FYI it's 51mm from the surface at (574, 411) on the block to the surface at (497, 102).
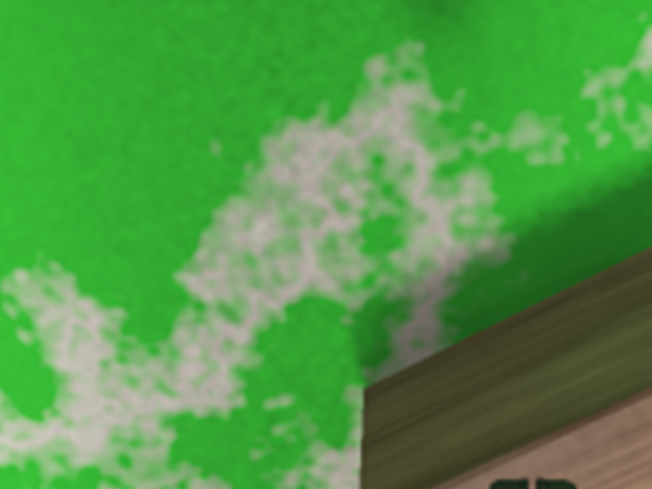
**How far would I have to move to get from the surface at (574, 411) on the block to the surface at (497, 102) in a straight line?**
51mm

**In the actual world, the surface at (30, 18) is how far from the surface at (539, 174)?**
84mm

